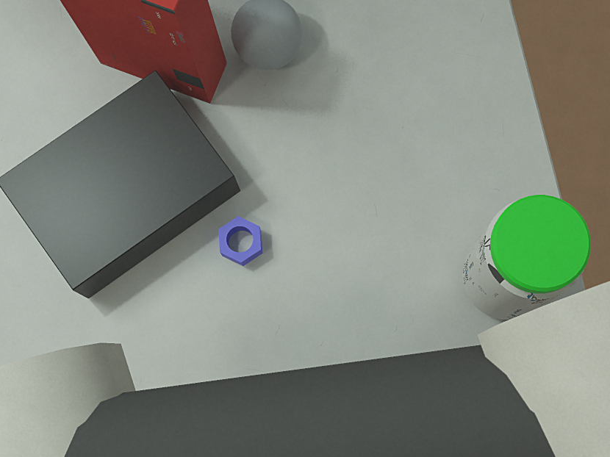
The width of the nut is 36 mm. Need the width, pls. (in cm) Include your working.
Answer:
Real span = 3.6 cm (from the question)
There's nothing to calculate: the width is 3.6 cm.
